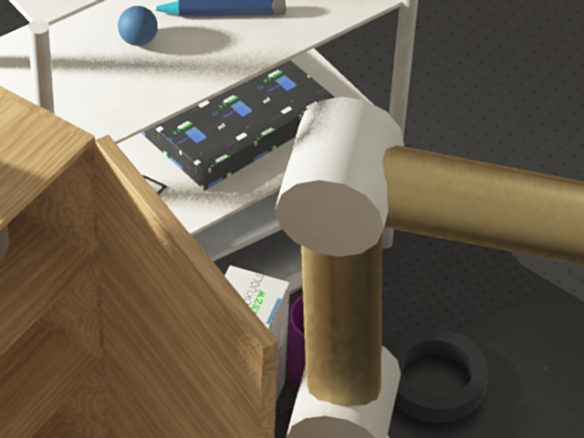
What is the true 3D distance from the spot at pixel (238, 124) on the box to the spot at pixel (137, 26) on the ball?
Around 0.22m.
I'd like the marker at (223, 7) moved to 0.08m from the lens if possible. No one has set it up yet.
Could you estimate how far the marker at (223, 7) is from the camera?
Around 2.08m.
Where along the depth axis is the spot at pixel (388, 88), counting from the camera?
Around 3.76m.
